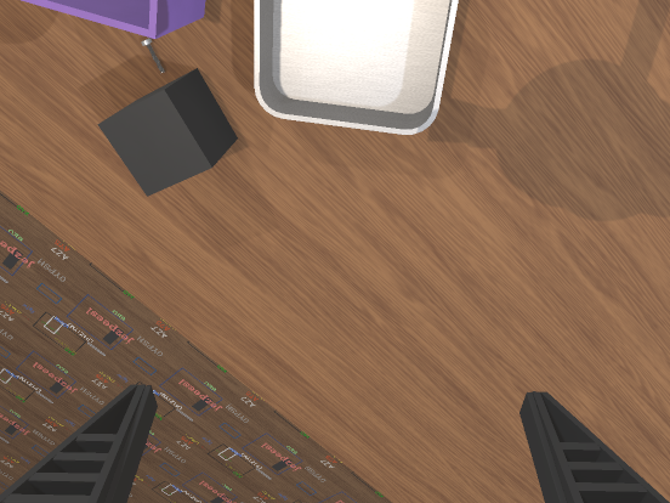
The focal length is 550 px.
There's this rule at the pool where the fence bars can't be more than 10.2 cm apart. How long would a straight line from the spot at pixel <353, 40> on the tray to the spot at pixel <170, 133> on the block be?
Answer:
About 14.3 cm.
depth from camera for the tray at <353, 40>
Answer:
About 39 cm.
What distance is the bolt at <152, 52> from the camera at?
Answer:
About 41.5 cm.
